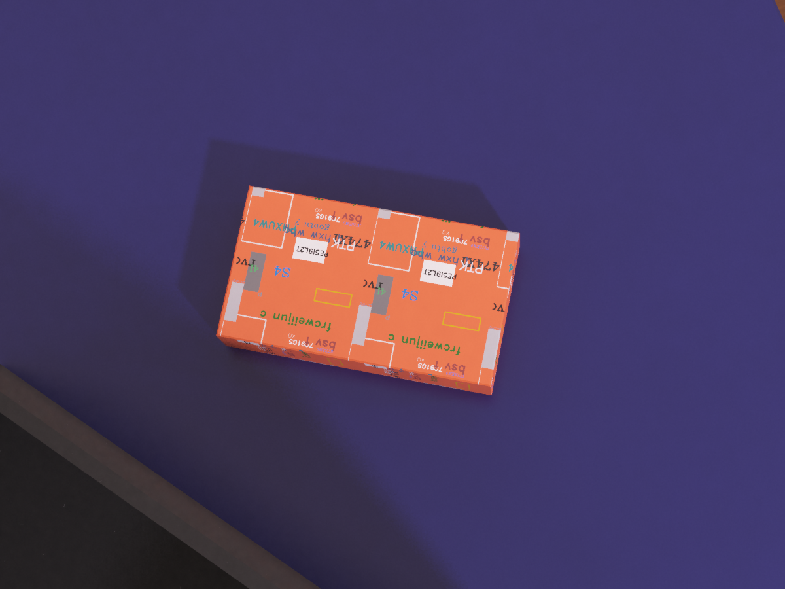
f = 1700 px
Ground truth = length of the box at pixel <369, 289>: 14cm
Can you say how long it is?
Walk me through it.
True span = 14.0 cm, as given
Answer: 14.0 cm
